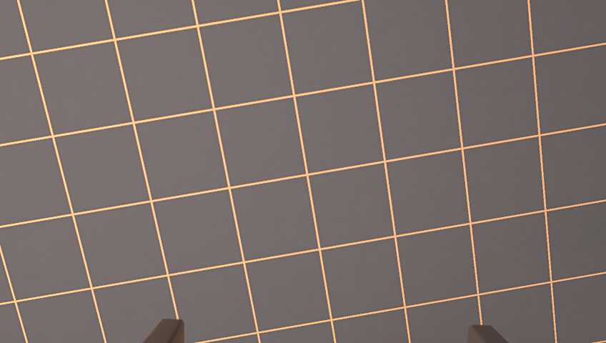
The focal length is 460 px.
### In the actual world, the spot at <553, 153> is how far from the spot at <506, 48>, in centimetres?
They're about 6.6 cm apart.

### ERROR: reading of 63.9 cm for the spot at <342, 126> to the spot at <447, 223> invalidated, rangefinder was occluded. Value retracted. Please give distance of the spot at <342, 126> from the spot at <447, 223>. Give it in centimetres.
My estimate is 8.3 cm.

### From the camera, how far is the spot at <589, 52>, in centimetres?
Roughly 24.9 cm from the viewpoint.

